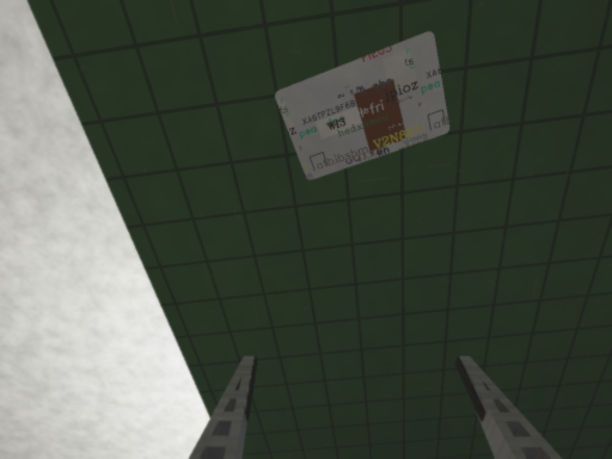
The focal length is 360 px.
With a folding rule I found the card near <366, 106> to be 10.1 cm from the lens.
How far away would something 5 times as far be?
50.5 cm

